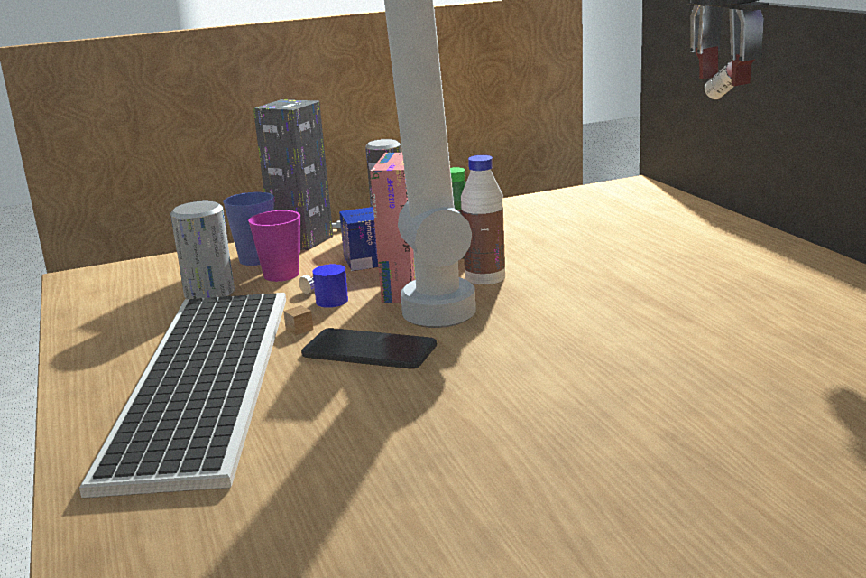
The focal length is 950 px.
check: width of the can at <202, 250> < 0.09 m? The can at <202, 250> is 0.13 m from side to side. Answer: No
